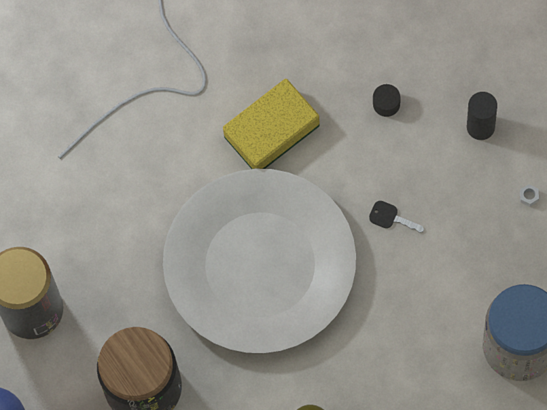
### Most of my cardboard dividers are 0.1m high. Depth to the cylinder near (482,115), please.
2.9m

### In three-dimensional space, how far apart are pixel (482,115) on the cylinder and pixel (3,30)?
0.5m

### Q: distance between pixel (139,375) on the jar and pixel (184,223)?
0.2m

